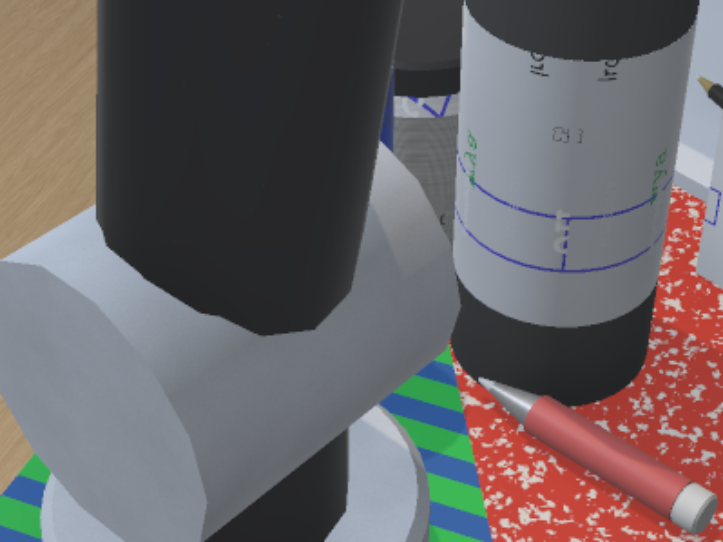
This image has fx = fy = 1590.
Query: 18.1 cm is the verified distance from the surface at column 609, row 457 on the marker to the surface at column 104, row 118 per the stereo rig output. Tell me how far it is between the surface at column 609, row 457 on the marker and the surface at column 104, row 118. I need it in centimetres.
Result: I'll go with the given 18.1 cm.
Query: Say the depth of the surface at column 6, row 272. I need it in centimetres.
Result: 32.4 cm.
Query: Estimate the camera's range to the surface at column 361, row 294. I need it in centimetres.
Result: 33.1 cm.
